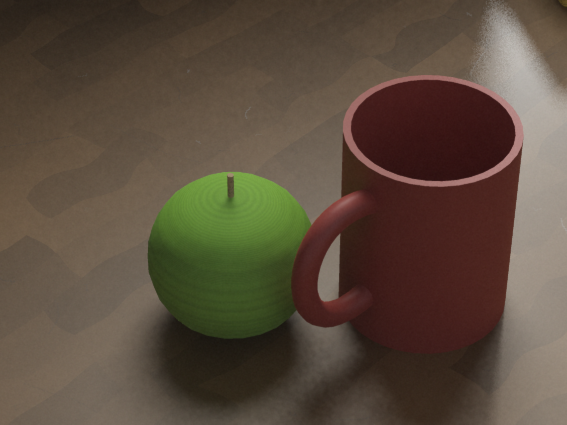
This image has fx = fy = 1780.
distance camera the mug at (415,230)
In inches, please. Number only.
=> 25.8
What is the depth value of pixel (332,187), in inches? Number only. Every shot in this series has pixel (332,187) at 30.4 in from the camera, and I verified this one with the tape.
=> 30.4
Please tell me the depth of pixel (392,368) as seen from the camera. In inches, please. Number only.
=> 27.2
